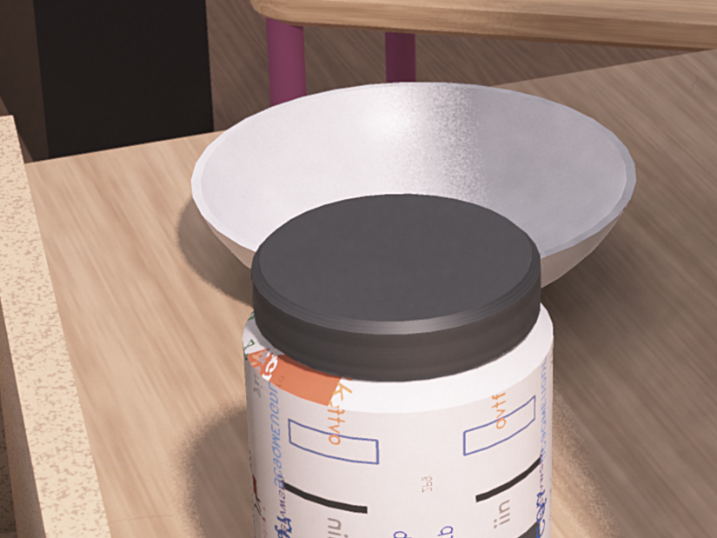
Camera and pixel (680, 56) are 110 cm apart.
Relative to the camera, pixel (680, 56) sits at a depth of 110 cm.
